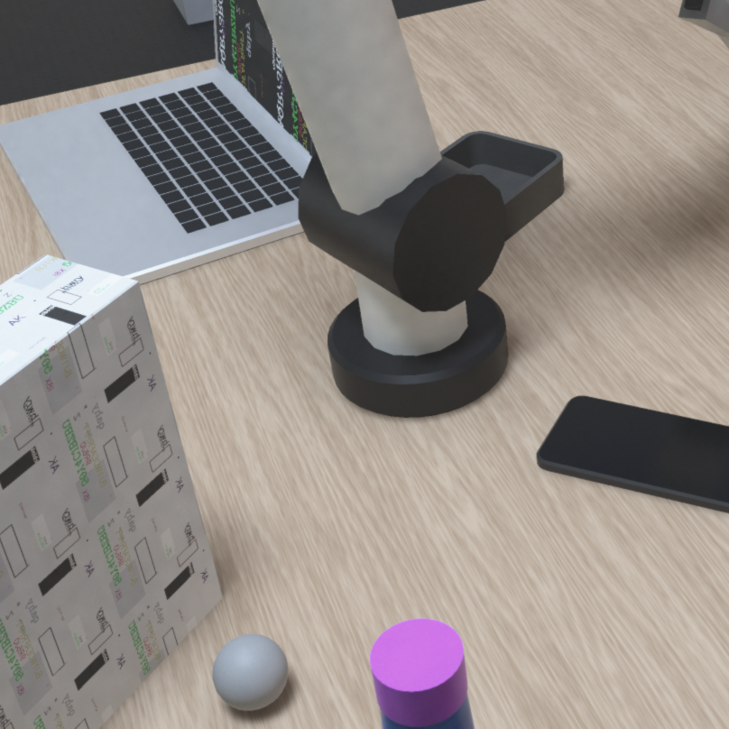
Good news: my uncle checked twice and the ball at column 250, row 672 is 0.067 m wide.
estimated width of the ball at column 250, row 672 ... 0.067 m
